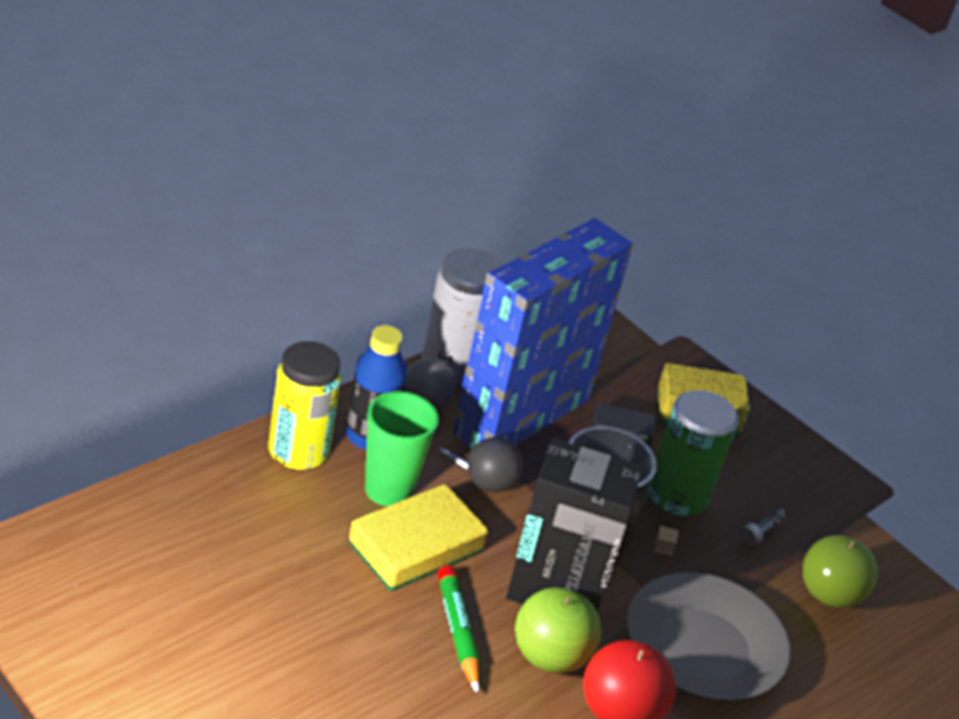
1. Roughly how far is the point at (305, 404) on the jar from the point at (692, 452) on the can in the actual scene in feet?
approximately 1.3 feet
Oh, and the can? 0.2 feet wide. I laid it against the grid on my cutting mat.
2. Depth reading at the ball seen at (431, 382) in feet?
approximately 5.6 feet
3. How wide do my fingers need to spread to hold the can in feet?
0.2 feet
